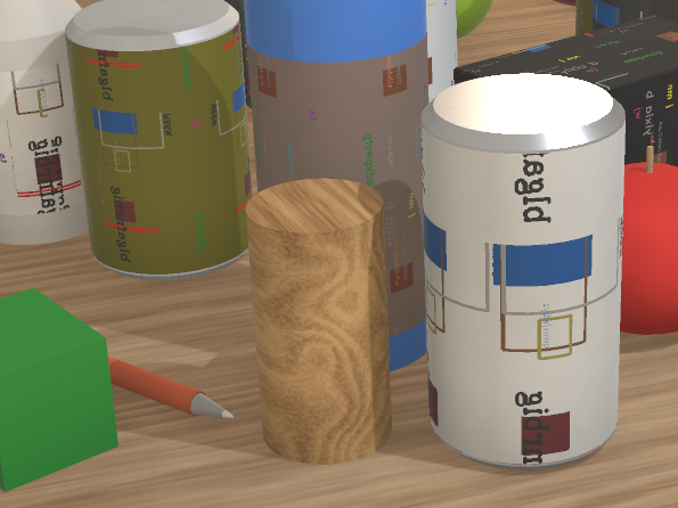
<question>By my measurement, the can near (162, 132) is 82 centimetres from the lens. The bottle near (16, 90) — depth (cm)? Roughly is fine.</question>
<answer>87 centimetres</answer>
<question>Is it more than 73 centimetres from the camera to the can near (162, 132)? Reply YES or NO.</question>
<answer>YES</answer>
